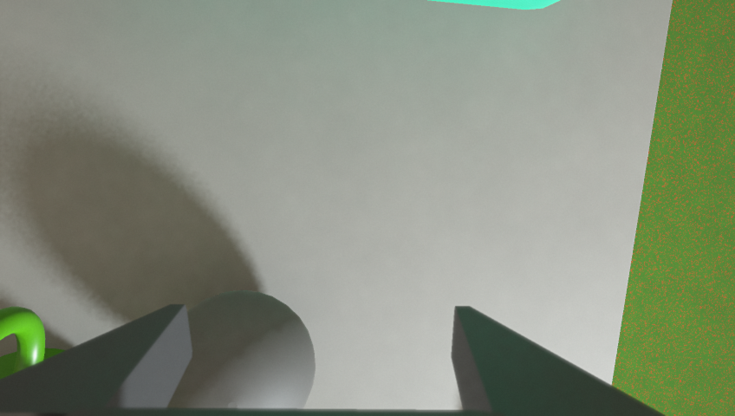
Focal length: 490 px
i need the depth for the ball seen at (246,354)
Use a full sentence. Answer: The z-distance from the camera to the ball seen at (246,354) is 18.7cm.
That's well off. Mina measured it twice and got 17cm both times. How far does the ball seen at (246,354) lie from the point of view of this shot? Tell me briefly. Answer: The scene depth at the ball seen at (246,354) is 17cm.
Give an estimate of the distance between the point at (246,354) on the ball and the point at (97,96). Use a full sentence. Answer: The point at (246,354) on the ball and the point at (97,96) are 12.4cm apart.
